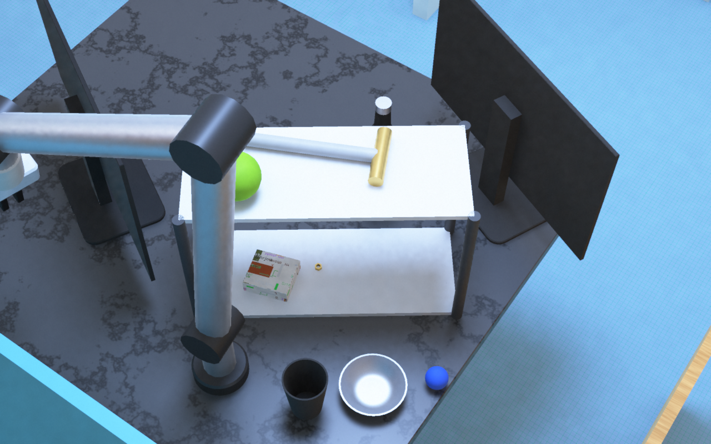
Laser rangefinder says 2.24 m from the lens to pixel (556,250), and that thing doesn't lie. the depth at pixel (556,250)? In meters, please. 2.24
